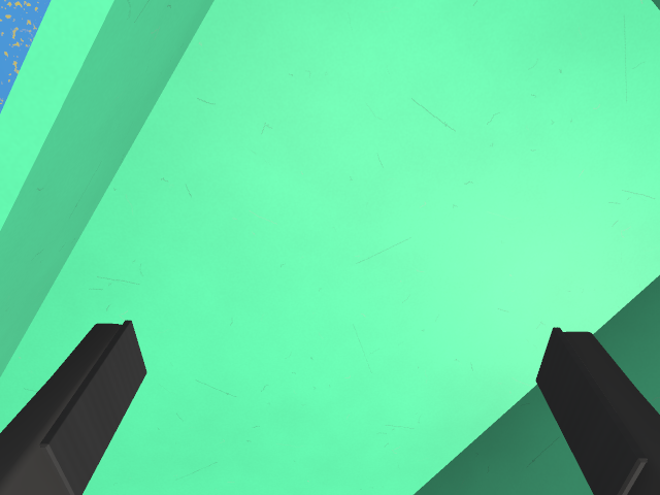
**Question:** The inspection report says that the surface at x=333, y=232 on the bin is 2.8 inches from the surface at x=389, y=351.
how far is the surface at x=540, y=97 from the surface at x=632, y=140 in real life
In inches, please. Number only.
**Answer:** 1.9

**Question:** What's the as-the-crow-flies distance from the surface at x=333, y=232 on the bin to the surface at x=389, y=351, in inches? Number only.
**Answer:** 2.8

